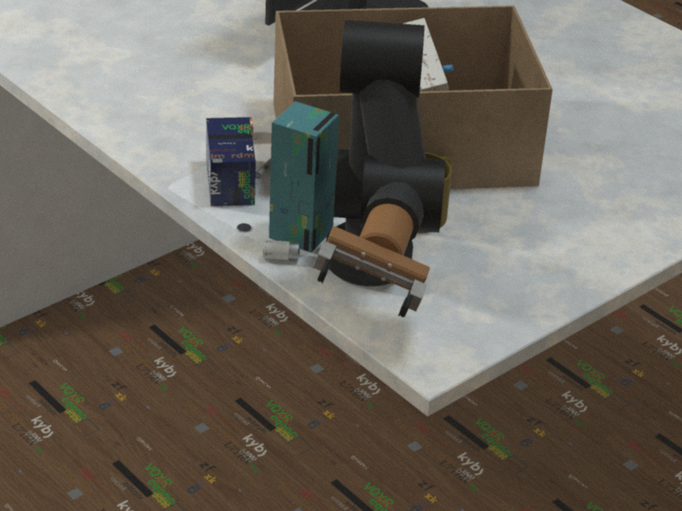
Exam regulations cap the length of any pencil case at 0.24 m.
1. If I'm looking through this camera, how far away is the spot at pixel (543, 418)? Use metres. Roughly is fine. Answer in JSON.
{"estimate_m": 3.3}
